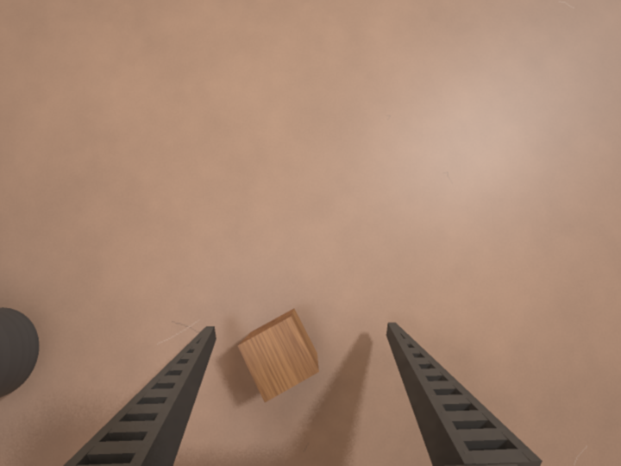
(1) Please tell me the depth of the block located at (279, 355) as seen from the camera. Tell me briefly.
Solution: It's about 110 mm away.
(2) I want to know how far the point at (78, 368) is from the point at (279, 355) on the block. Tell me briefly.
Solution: Roughly 106 mm in a straight line.
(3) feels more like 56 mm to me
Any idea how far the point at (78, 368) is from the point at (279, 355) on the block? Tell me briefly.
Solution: Roughly 106 mm in a straight line.
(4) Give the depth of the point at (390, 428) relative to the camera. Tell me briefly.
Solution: Close to 129 mm.
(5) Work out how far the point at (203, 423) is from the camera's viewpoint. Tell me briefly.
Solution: 129 mm.
